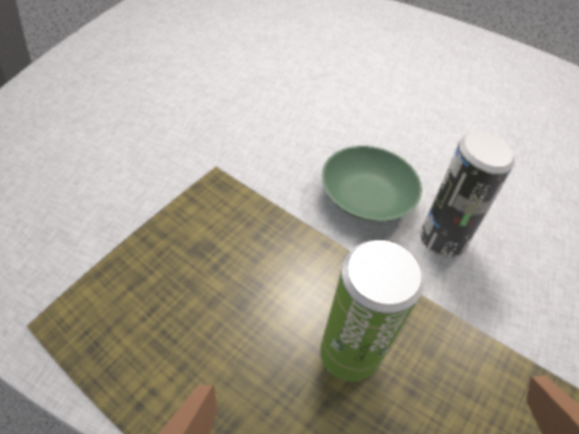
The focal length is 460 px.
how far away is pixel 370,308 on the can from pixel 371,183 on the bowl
Roughly 26.6 centimetres.
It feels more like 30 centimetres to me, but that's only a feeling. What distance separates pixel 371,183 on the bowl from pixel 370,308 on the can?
I get 26.6 centimetres.
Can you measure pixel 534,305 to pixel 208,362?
Estimated: 32.5 centimetres.
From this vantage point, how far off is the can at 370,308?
Roughly 26.1 centimetres from the viewpoint.
